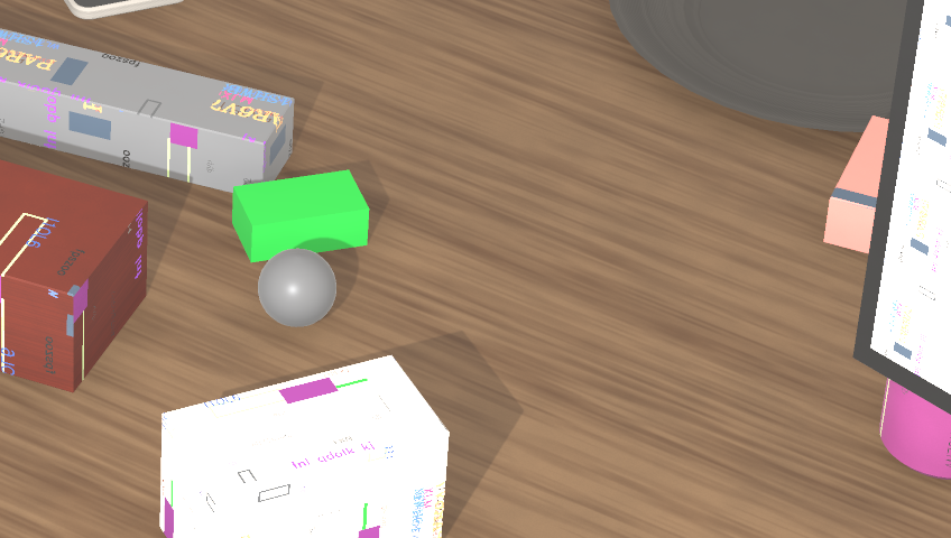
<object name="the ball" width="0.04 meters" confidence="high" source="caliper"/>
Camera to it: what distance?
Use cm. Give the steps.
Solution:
Physical size: about 4.0 cm (as stated)
Edges: (258, 288), (335, 288)
Apparent size = 335 - 258 = 77 px
Focal length: about 4000 px
Depth = focal length * physical size / apparent size = 4000 * 4.0 / 77 = 207.8 cm
